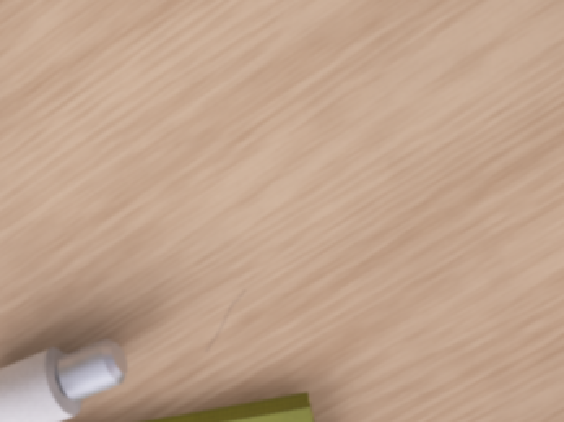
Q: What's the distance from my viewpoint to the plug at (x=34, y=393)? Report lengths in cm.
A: That's 17.7 centimeters.
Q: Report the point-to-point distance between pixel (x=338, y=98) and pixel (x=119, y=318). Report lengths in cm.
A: That's roughly 6.9 centimeters.
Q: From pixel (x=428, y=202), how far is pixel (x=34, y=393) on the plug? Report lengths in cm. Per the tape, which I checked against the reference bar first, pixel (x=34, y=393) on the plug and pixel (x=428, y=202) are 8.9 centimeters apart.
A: I get 8.9 centimeters.
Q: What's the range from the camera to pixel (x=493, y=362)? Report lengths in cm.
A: 19 centimeters from the camera.
